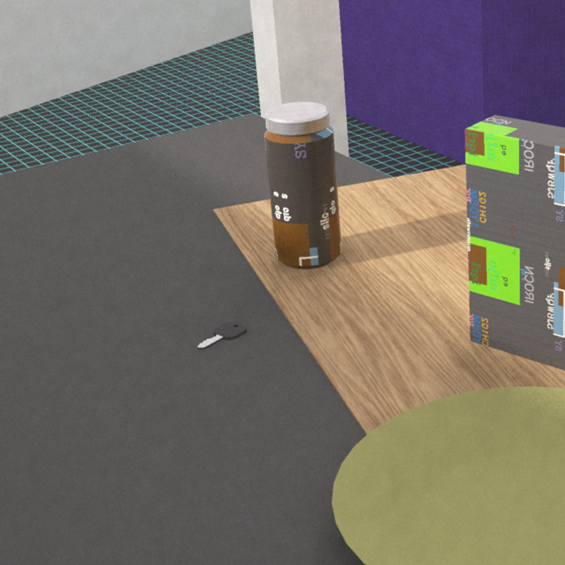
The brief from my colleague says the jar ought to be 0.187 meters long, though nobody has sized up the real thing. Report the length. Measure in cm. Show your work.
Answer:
Depth ≈ 113.6 cm
Edges: (295, 102), (311, 268)
Size in pixels = √((311 - 295)² + (268 - 102)²) = 167 px
Focal length ≈ 1270 px
Real size = depth · size in pixels / focal length = 113.6 · 167 / 1270 = 14.9 cm
